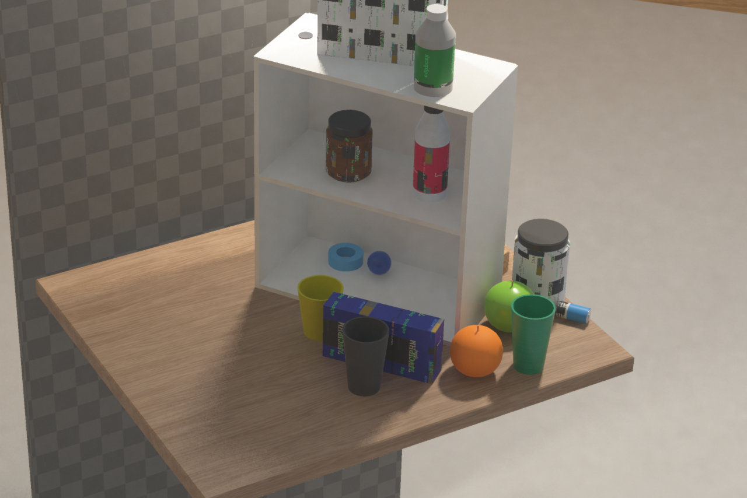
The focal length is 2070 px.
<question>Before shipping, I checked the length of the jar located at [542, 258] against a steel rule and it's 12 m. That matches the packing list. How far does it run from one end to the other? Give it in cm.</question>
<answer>That 12 m doesn't fit this picture. I'd estimate 12 cm.</answer>
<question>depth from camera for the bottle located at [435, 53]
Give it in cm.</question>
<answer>About 301 cm.</answer>
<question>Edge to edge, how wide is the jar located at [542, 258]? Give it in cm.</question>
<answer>About 9 cm.</answer>
